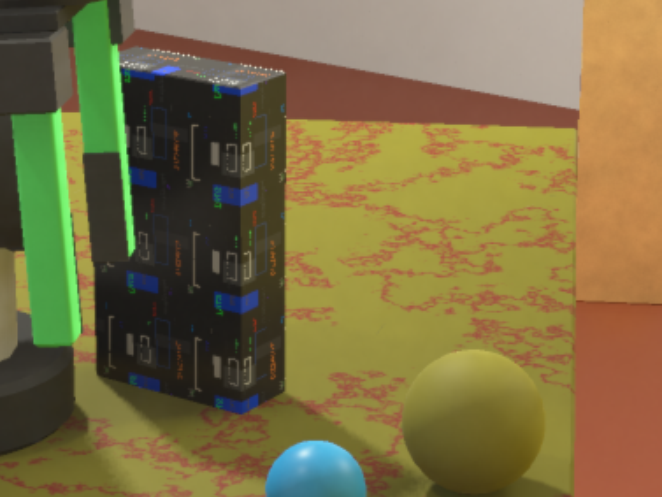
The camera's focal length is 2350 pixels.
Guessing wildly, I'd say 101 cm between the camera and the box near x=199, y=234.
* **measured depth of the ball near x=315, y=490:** 98 cm
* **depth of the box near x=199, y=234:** 112 cm
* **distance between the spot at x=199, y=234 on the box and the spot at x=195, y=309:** 4 cm
